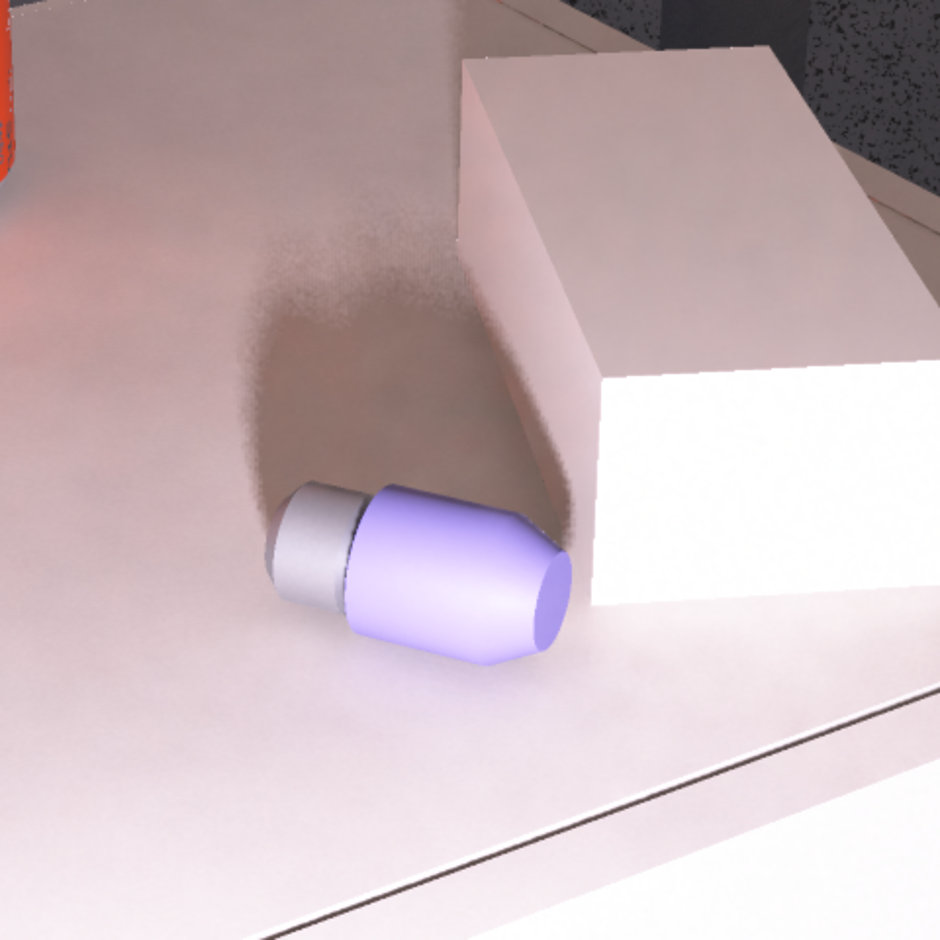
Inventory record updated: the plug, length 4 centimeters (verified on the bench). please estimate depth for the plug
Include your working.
Physical size ≈ 4.0 cm (as stated)
Edge pixels: (268, 530), (566, 605)
Apparent size = sqrt((566 - 268)^2 + (605 - 530)^2) = 307 px
Focal length ≈ 3470 px
Distance from the camera = focal length * physical size / apparent size = 3470 * 4.0 / 307 = 45.2 cm
